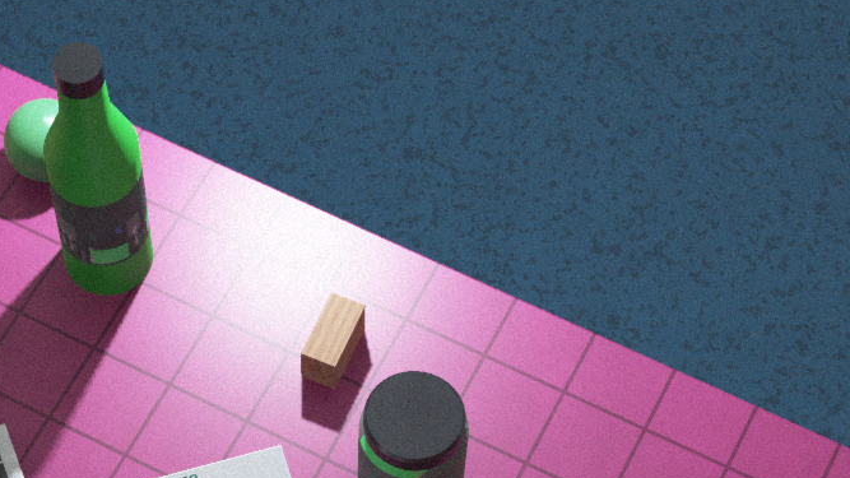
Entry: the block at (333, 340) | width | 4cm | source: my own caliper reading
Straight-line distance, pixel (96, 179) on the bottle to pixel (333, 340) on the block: 26cm.
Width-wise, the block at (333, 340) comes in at 4cm.
